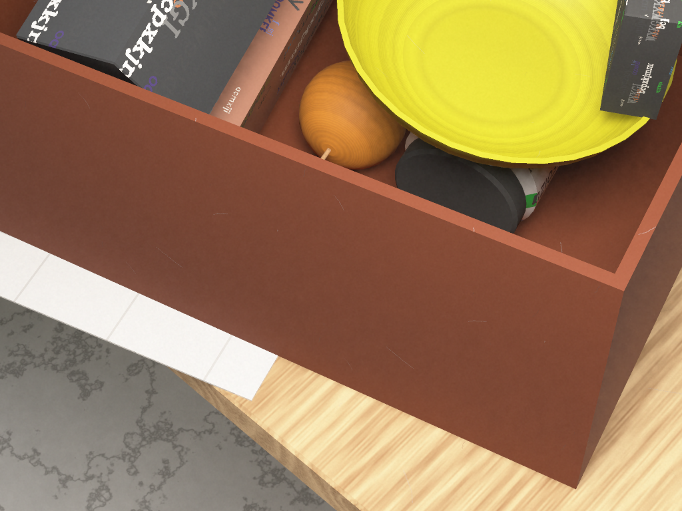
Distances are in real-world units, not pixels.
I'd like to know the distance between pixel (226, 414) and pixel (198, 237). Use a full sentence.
Measured point to point, pixel (226, 414) and pixel (198, 237) are 11.2 cm apart.
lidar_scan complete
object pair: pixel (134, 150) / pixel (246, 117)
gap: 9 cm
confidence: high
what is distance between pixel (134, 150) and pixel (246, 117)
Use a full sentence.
The direct distance between pixel (134, 150) and pixel (246, 117) works out to 9 cm.
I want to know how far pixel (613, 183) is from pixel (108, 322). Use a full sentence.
In the real scene, pixel (613, 183) and pixel (108, 322) are separated by 28.4 cm, point to point.
